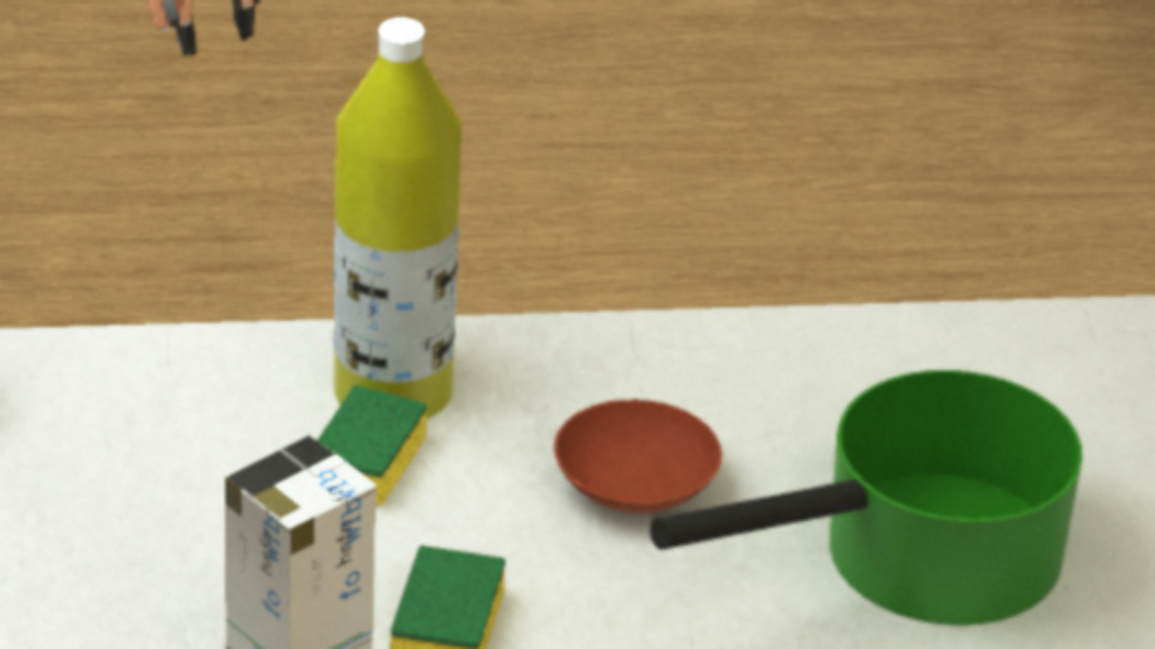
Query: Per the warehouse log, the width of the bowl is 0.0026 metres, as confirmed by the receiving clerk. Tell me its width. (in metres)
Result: That 0.0026 metres doesn't fit this picture. I'd estimate 0.12 metres.
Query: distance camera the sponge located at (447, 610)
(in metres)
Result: About 2.9 metres
